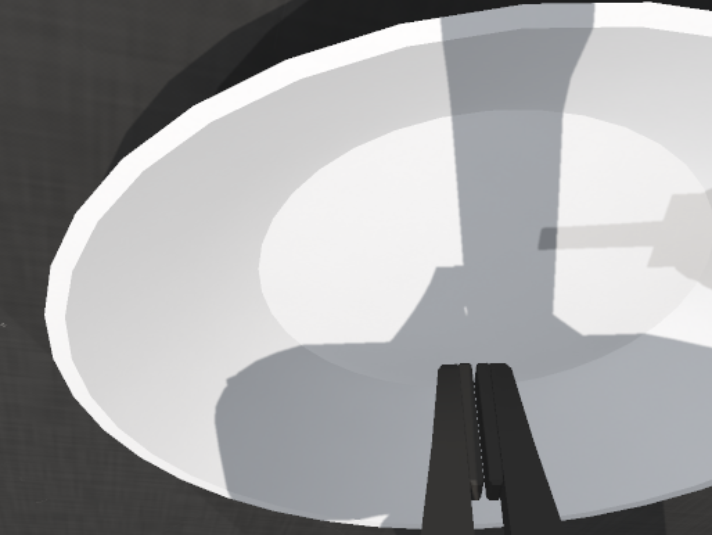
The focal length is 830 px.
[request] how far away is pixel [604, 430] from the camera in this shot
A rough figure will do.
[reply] around 19 centimetres
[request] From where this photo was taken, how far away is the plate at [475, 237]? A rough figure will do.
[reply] around 15 centimetres
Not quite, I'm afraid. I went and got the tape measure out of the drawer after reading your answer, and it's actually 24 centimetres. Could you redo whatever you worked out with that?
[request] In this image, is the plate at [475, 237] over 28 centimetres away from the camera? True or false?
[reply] false
